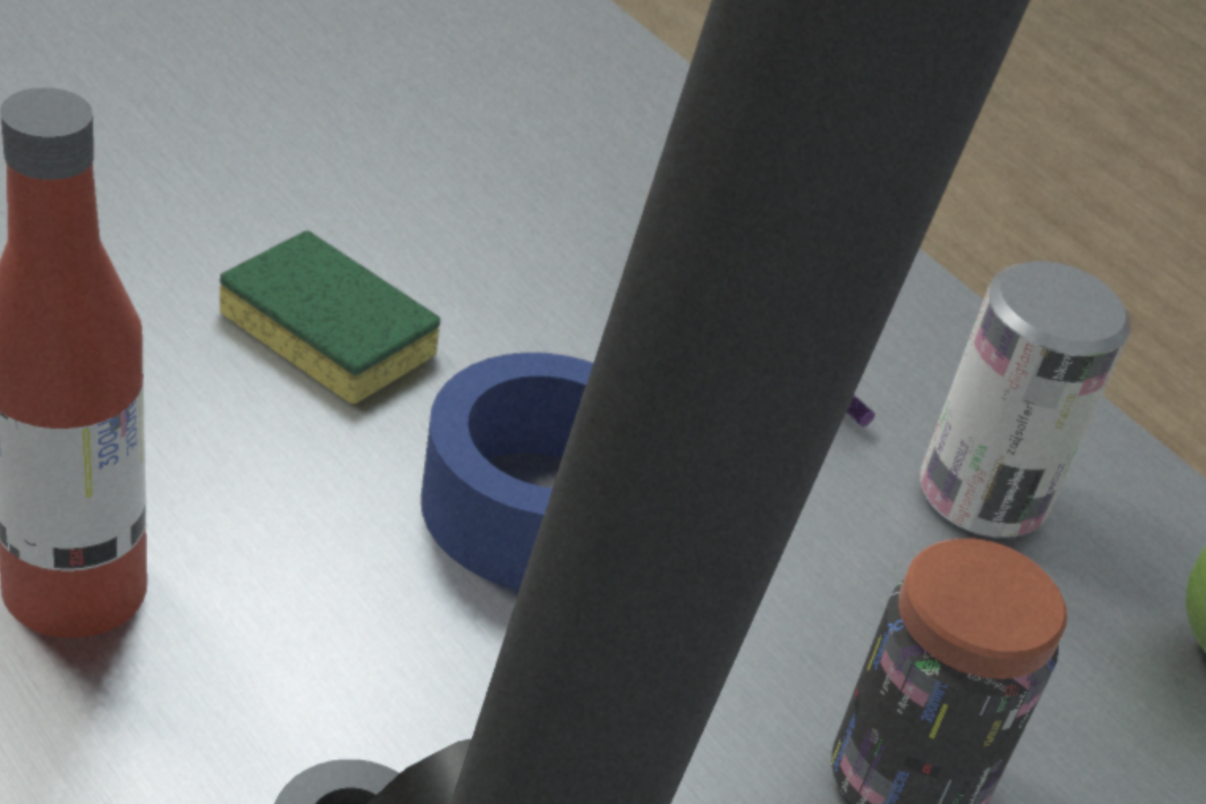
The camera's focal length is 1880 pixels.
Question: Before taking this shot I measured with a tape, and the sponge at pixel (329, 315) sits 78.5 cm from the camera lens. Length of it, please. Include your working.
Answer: Distance ≈ 78.5 cm (from the question)
Opposite edges: (250, 259), (409, 369)
Span in the image = √((409 - 250)² + (369 - 259)²) = 193 px
Physical span = distance · span in the image / focal length = 78.5 · 193 / 1880 = 8.1 cm
